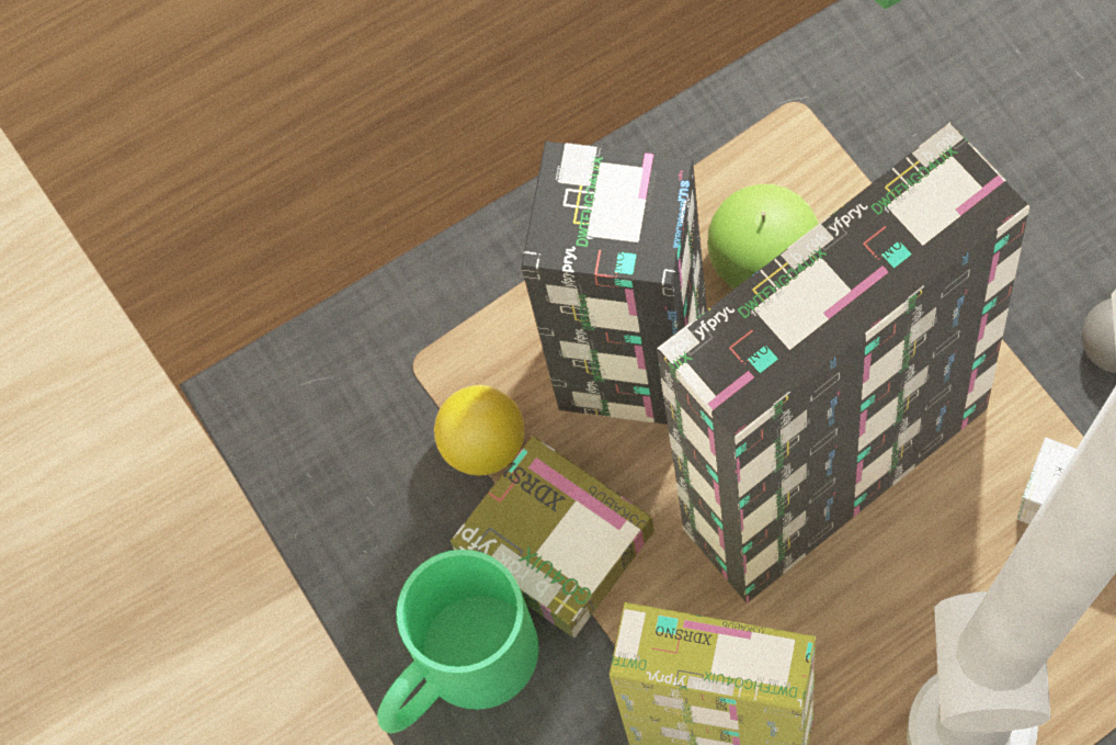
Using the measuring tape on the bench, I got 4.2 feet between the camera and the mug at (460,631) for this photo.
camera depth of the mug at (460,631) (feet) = 4.2
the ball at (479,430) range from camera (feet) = 4.2
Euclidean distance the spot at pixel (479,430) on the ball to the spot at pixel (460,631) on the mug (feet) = 0.3
